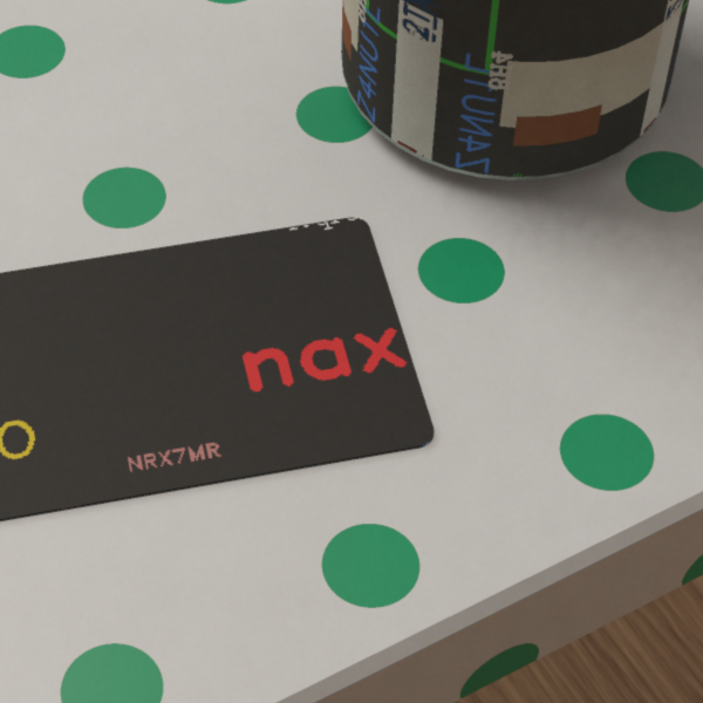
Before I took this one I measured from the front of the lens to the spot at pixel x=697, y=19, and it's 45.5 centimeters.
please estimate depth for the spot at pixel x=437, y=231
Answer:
40.9 centimeters
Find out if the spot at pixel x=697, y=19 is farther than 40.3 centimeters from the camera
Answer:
yes
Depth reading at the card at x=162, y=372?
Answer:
38.2 centimeters
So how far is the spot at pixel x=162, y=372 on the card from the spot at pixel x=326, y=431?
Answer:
3.8 centimeters
